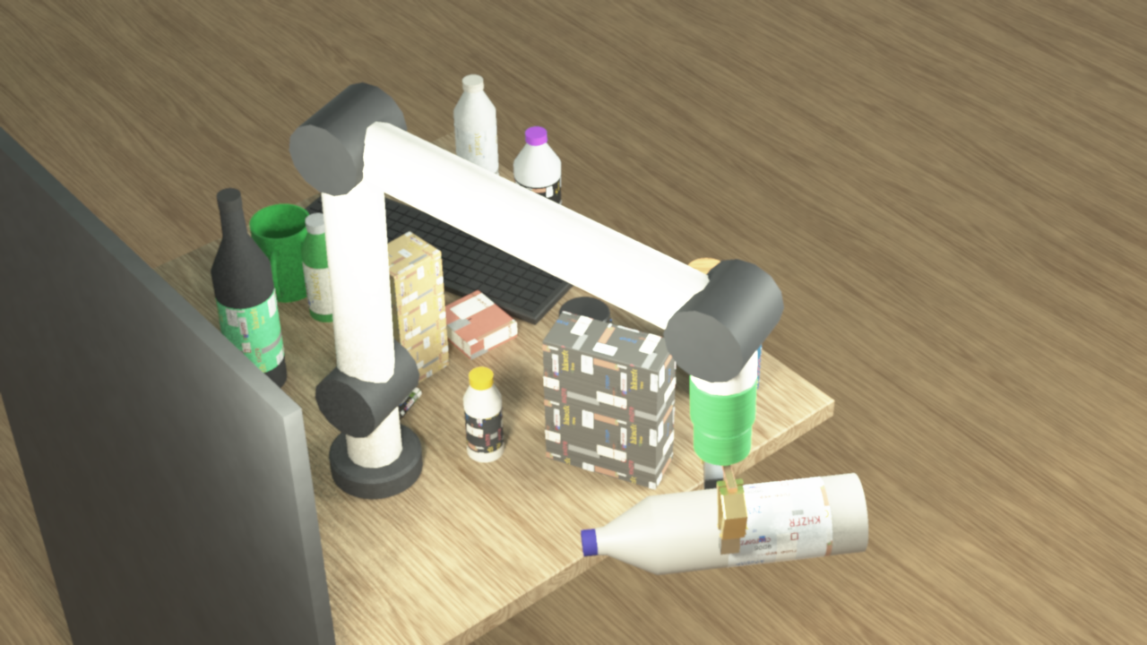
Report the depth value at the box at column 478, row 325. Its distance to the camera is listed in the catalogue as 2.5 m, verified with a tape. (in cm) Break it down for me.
Depth ≈ 250.0 cm, as given
Answer: 250.0 cm
